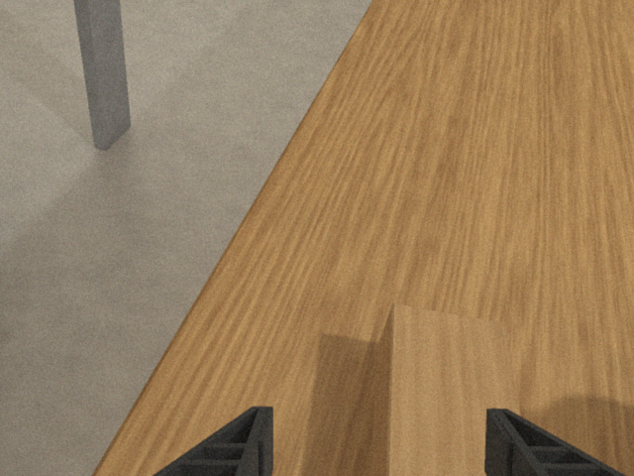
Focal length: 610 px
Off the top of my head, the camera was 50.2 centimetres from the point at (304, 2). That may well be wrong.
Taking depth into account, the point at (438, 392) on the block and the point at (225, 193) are 135.8 centimetres apart.
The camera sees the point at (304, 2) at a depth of 239.8 centimetres.
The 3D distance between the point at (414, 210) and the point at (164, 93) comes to 162.3 centimetres.
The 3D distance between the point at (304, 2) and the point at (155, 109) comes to 95.7 centimetres.
